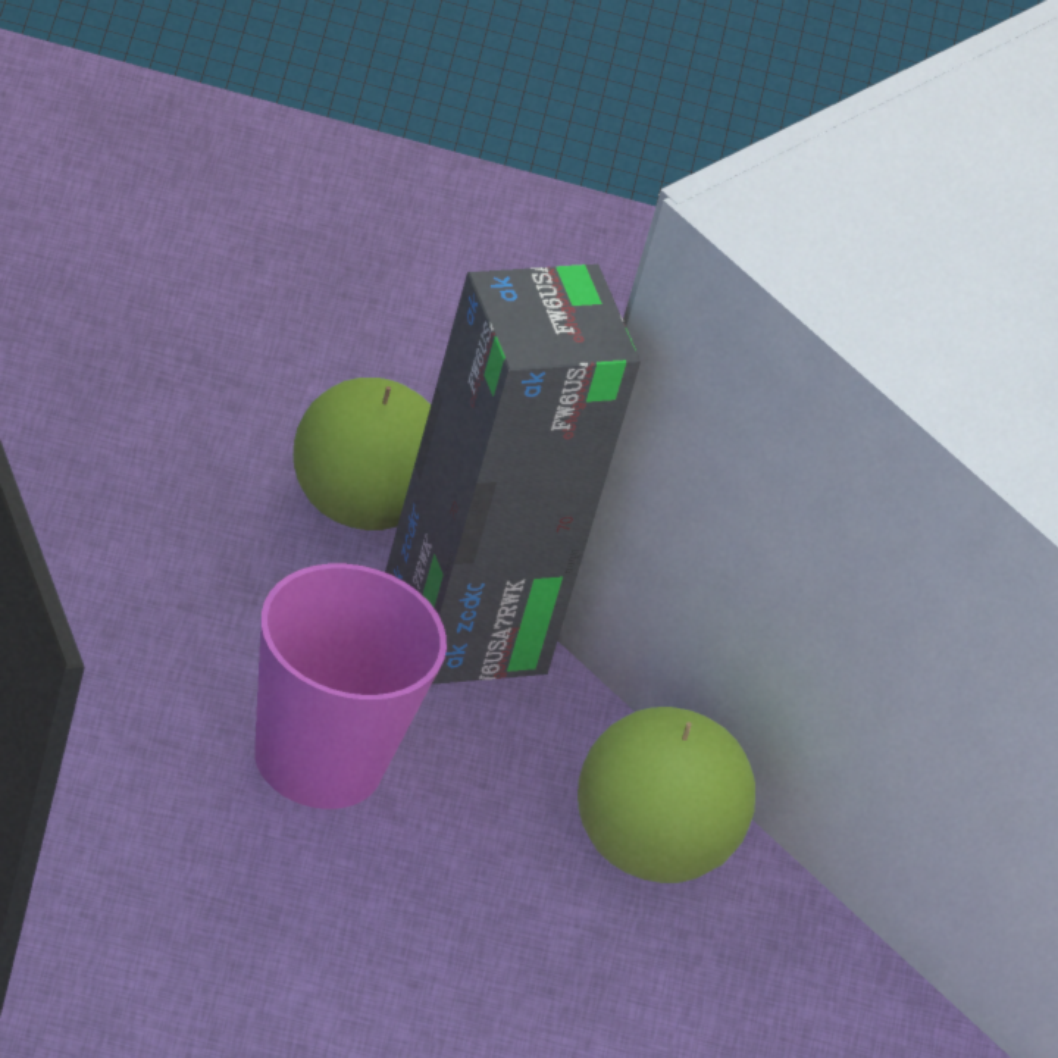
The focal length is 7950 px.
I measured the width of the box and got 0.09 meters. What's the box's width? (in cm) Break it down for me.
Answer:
Physical size = 9.0 cm (given)
There's nothing to calculate: the width is 9.0 cm.
